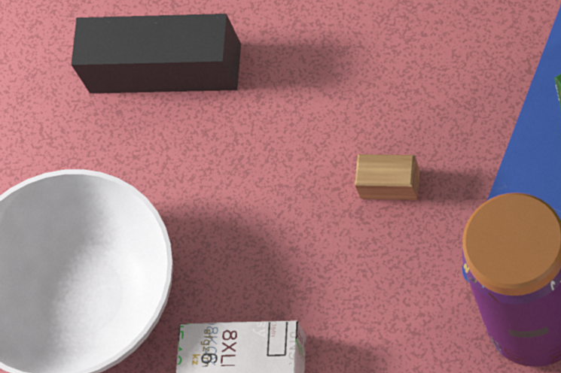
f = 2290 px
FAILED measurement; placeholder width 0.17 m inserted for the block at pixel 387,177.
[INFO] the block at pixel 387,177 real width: 0.03 m
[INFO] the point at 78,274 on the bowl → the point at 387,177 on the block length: 0.2 m
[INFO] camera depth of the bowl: 1.42 m
